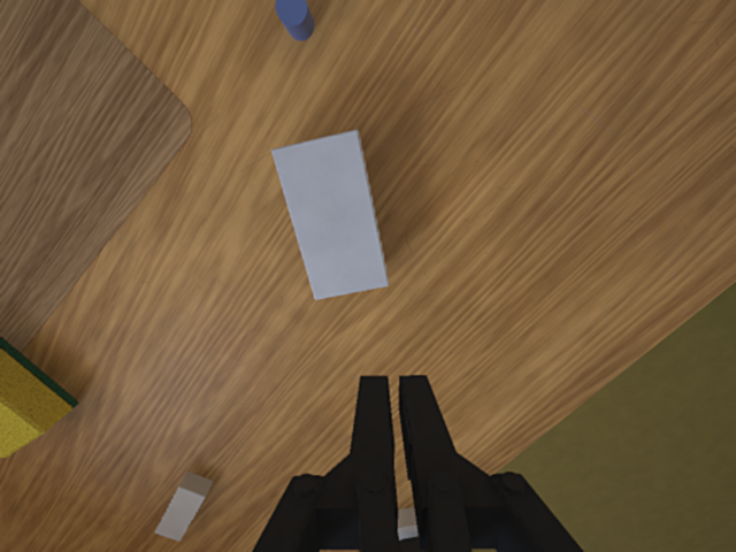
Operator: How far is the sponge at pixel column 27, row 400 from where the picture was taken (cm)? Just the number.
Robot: 26.5
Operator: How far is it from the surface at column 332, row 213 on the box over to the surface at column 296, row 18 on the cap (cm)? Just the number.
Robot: 10.6
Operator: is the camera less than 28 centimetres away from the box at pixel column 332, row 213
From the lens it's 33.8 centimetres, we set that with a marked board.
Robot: no
